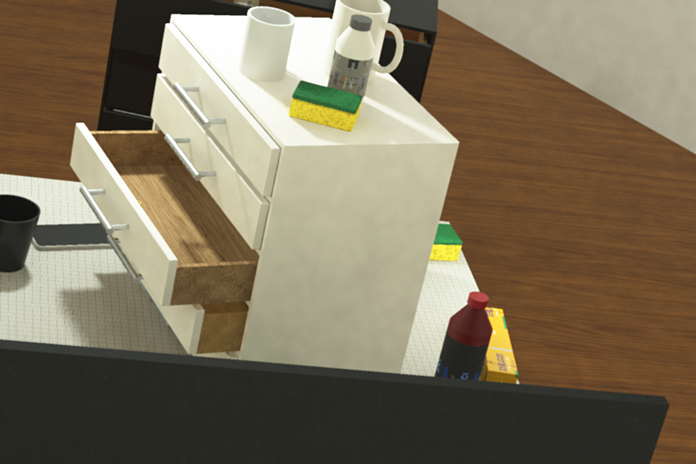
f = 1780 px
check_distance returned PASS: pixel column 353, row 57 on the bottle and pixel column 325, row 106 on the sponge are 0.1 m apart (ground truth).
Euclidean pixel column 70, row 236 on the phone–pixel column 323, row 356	0.59 m
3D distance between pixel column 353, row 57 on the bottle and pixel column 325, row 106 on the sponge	0.1 m
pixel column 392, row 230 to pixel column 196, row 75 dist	0.4 m
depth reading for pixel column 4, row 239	2.94 m
